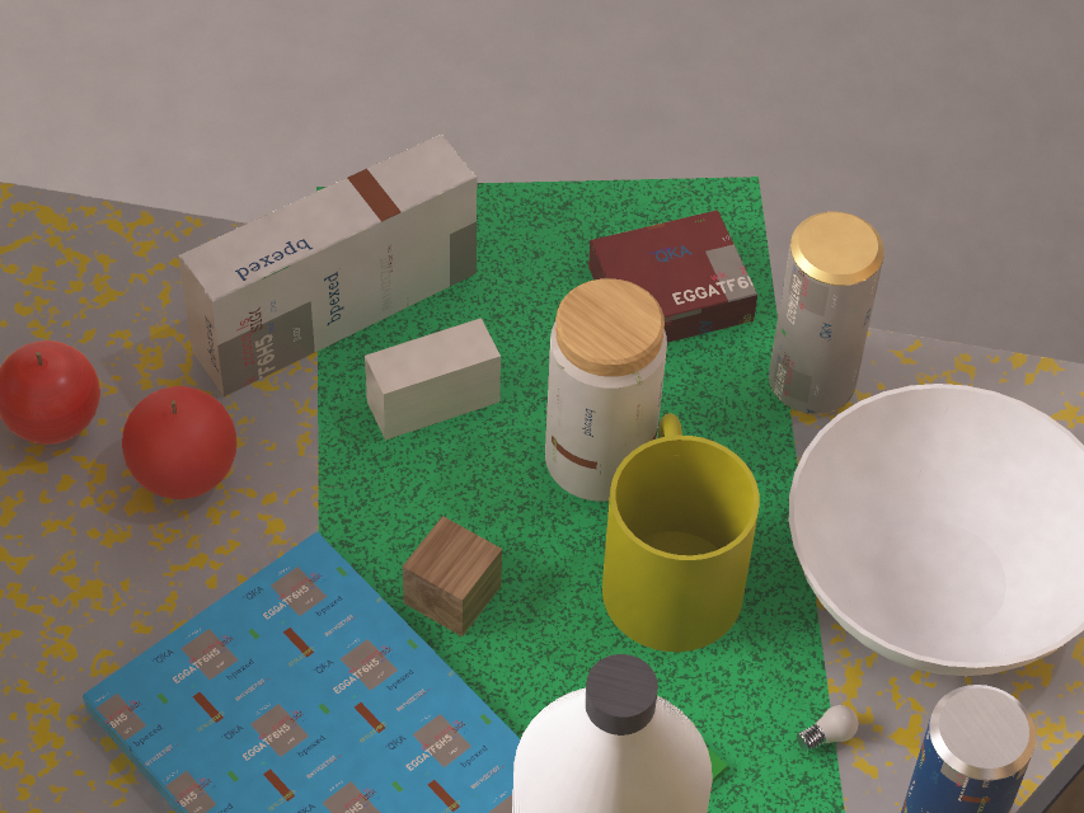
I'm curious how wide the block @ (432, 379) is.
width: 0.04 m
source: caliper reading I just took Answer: According to the information above, 0.04 m.
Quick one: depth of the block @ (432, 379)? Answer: It's 1.14 m away.
